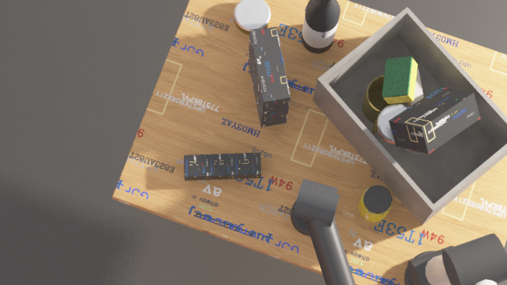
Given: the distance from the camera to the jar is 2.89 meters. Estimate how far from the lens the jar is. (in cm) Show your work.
Depth ≈ 289.0 cm, as given
There's nothing to calculate: the depth is 289.0 cm.
